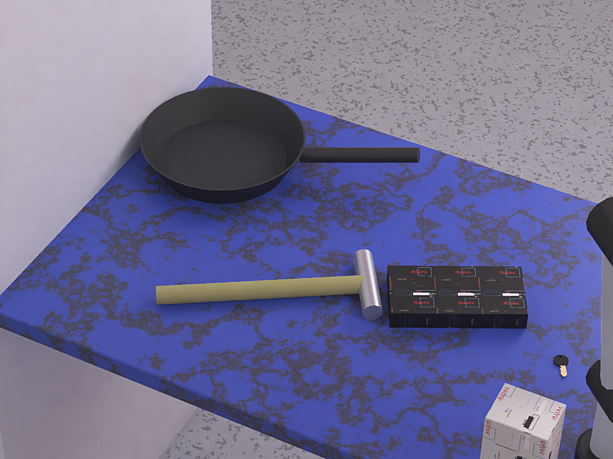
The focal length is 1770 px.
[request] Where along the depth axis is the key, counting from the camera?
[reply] around 7.5 feet
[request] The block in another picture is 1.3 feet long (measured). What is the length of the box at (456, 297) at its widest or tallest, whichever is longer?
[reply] around 0.6 feet
